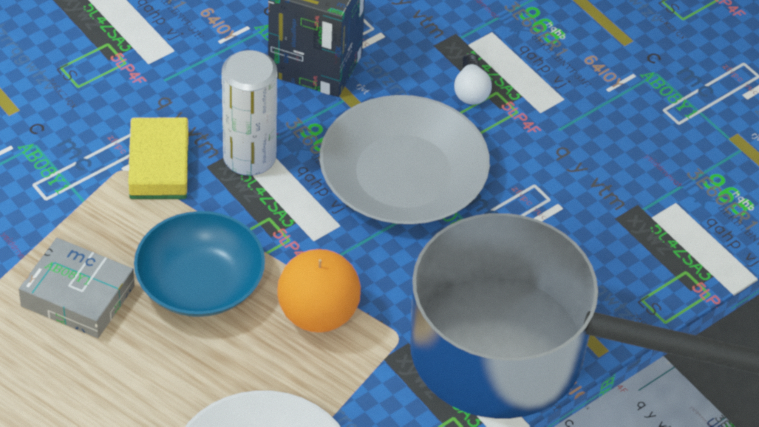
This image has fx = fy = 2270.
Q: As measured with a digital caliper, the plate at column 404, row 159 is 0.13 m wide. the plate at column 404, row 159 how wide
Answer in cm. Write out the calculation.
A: True size = 13.0 cm (from the question)
No estimate is needed, so the answer is 13.0 cm.
